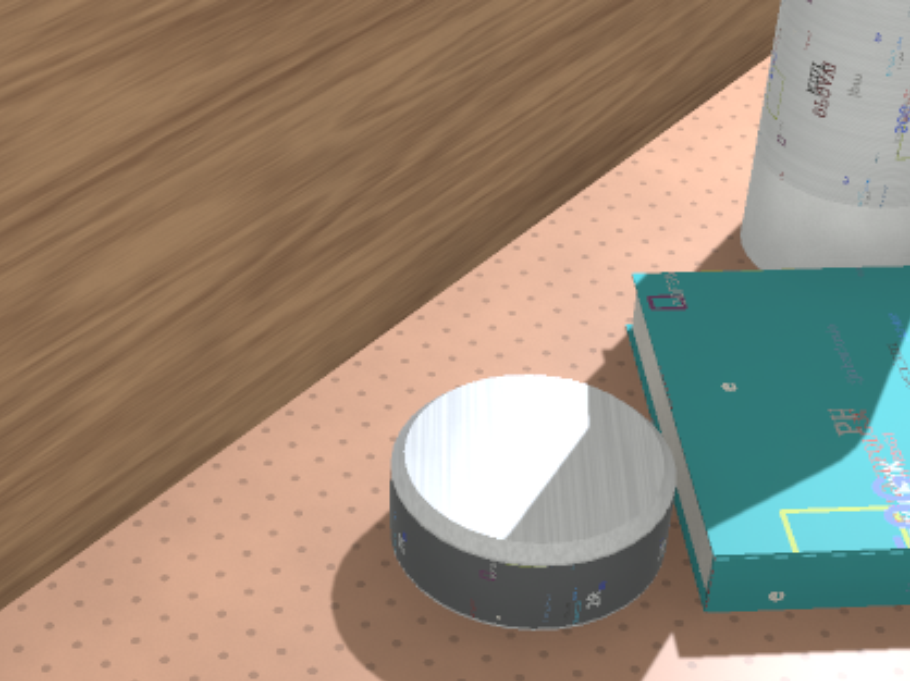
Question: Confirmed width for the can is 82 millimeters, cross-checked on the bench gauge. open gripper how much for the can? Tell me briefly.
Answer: 82 millimeters wide.

